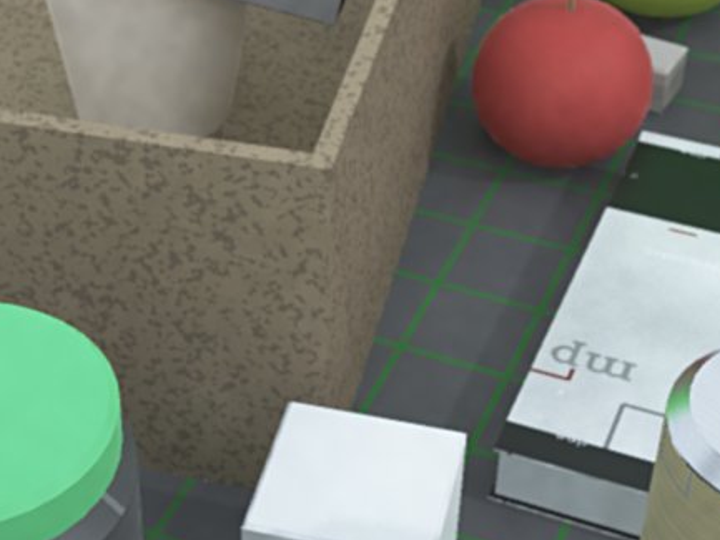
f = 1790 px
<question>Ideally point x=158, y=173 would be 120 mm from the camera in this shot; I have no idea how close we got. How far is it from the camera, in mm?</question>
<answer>approximately 462 mm</answer>
